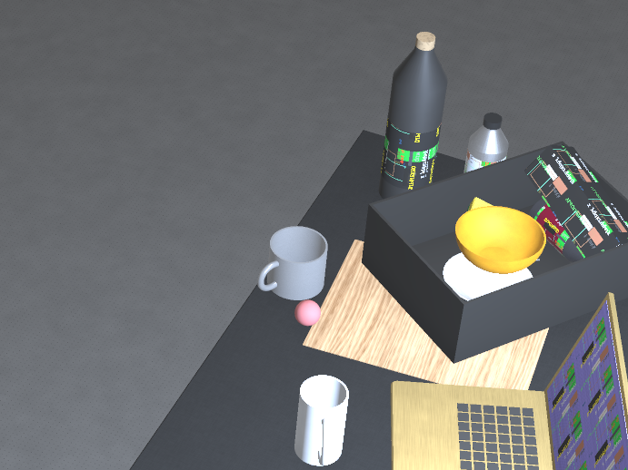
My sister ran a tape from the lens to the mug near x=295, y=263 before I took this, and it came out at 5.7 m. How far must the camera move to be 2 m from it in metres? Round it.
3.7 m

